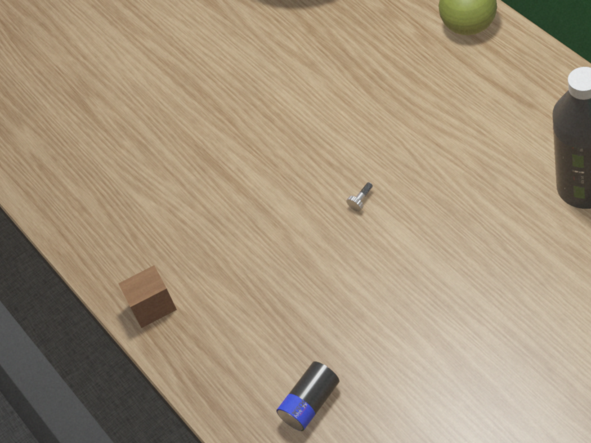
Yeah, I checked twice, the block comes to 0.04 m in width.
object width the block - 0.04 m
